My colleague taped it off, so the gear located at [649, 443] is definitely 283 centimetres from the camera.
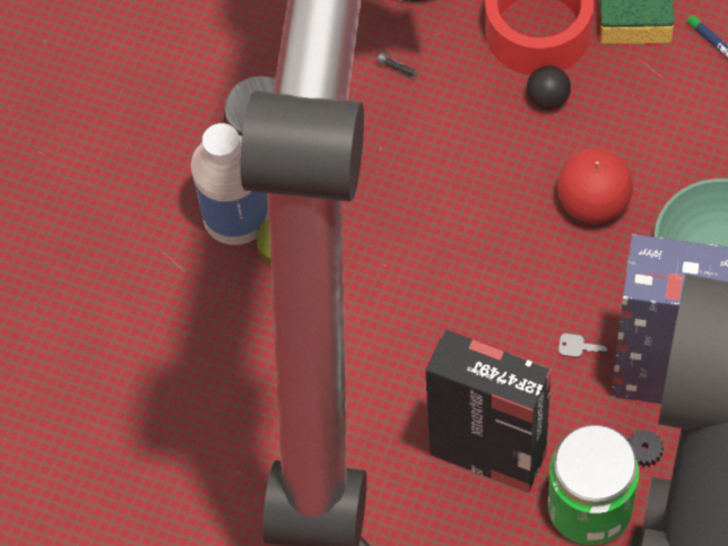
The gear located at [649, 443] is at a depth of 283 centimetres.
